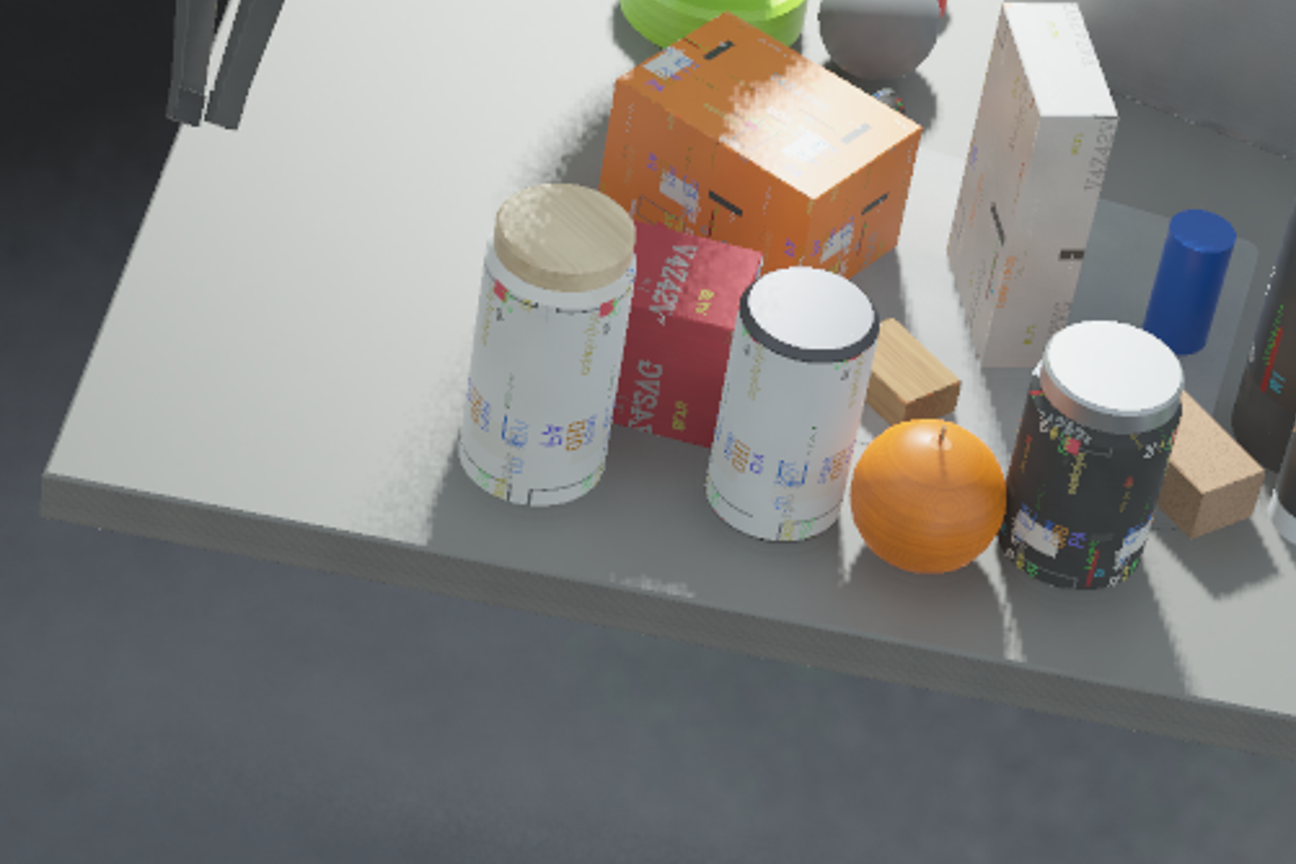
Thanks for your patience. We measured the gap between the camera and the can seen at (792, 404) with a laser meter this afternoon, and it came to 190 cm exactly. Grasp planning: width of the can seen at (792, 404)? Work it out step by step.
Depth = 190.0 cm (given)
Endpoints: (722, 391), (859, 418)
Apparent size = √((859 - 722)² + (418 - 391)²) = 140 px
Focal length ≈ 4110 px
Physical size = depth × apparent size / focal length = 190.0 × 140 / 4110 = 6.5 cm
